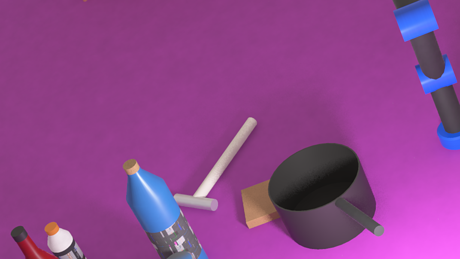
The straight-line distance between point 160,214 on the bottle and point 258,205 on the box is 0.3 m.
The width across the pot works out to 0.2 m.
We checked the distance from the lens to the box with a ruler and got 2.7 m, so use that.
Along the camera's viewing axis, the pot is 2.7 m out.
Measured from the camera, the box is 2.7 m away.
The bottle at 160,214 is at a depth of 2.5 m.
